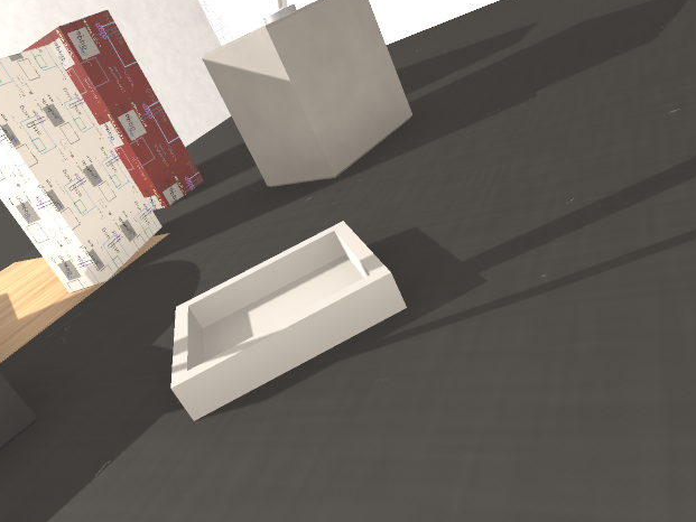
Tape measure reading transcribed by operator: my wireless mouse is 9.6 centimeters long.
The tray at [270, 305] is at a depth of 28.5 centimeters.
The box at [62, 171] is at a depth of 44.2 centimeters.
